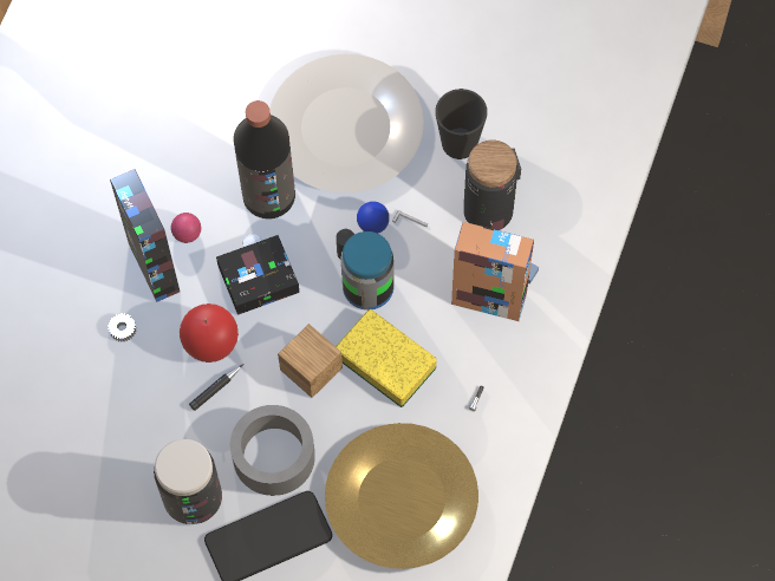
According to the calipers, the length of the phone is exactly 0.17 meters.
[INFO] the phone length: 0.17 meters
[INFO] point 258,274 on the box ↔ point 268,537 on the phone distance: 0.4 meters
